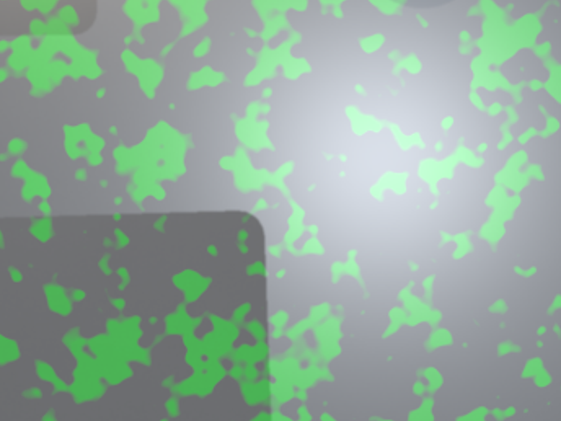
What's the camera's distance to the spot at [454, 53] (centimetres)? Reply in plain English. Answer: In camera coordinates, the spot at [454, 53] has a depth of 22.3 cm.
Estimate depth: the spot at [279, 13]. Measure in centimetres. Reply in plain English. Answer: The spot at [279, 13] is at a depth of 22 cm.
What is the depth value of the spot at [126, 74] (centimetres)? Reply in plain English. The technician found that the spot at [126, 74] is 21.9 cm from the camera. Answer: The spot at [126, 74] sits 21.9 cm from the camera.
